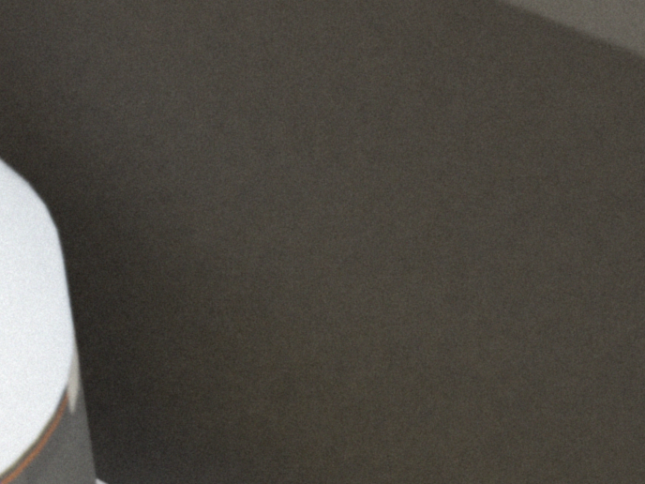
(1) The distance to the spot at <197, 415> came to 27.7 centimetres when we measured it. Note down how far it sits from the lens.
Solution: 27.7 centimetres
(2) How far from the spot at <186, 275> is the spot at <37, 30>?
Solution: approx. 4.8 centimetres
